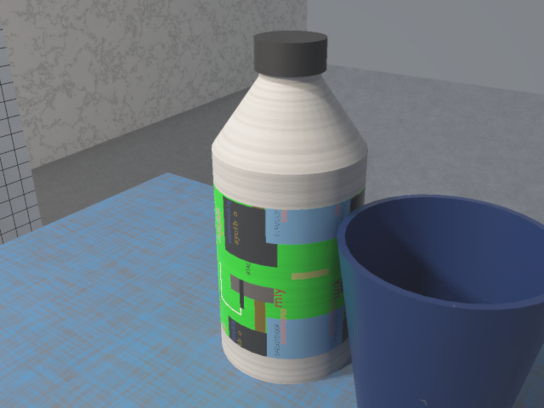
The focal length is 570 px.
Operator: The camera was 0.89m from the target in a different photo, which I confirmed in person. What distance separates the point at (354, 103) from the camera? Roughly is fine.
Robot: 4.01m
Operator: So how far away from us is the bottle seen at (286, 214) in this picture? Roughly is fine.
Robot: 0.23m
